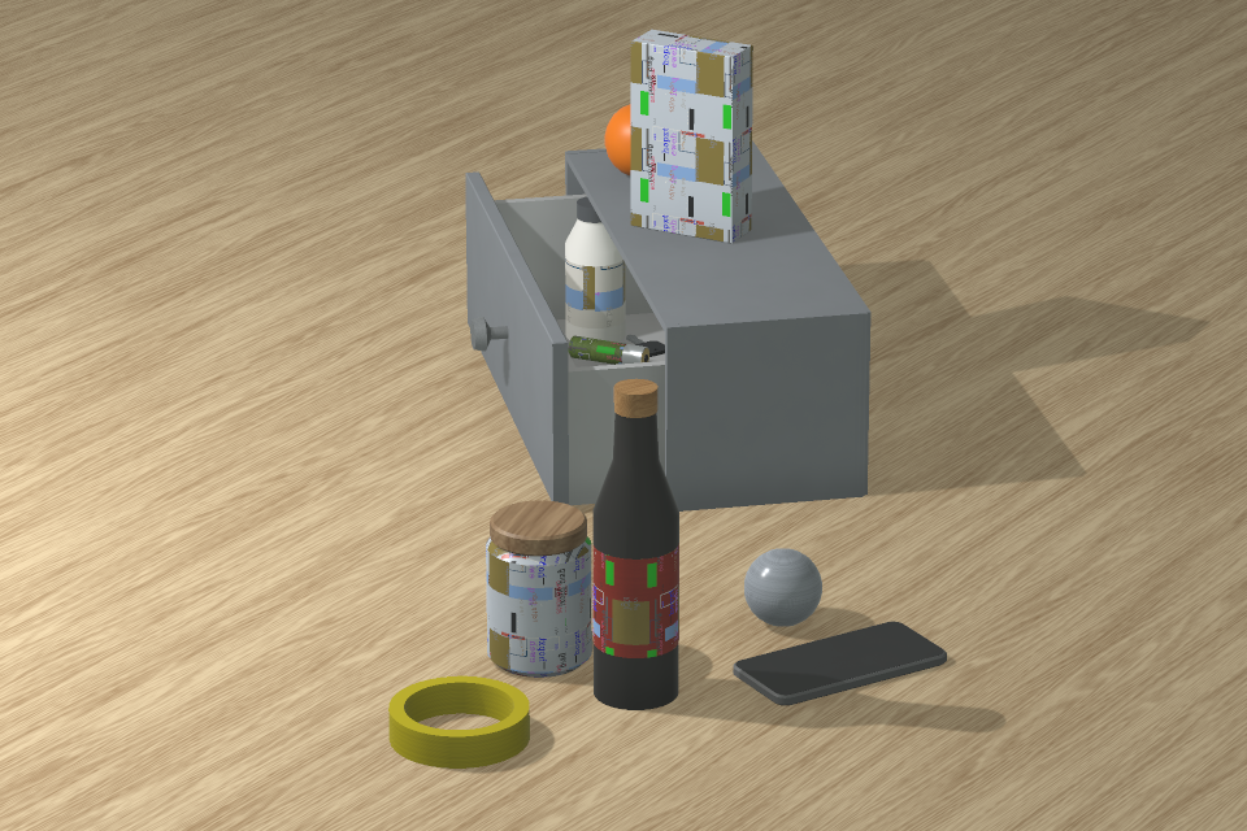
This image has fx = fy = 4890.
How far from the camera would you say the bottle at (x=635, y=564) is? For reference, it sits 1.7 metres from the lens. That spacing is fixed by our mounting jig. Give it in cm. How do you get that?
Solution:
Depth: about 170.0 cm (as stated)
There's nothing to calculate: the depth is 170.0 cm.
